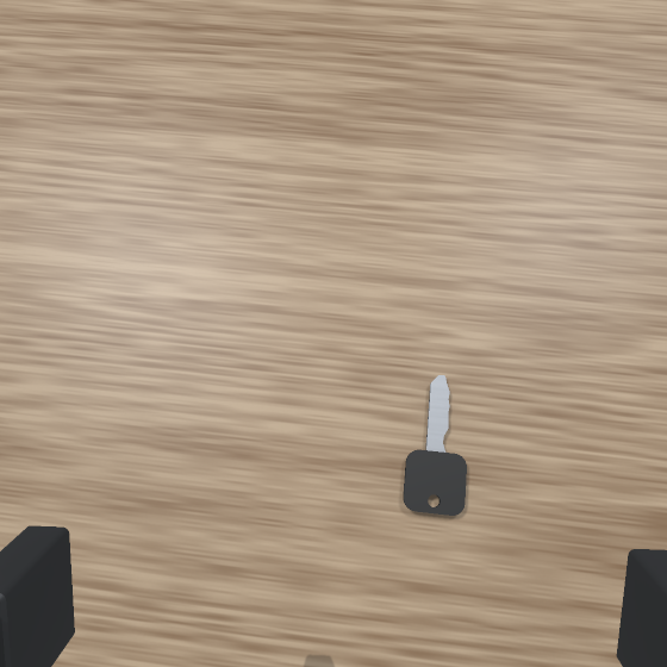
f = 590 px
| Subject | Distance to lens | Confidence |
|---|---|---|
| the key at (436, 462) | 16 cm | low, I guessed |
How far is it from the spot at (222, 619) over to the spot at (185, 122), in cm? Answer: About 18.1 cm
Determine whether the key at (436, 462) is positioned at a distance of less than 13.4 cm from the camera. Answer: Nope
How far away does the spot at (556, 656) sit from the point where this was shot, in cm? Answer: About 18.2 cm
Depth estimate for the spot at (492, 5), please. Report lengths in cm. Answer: About 24.2 cm
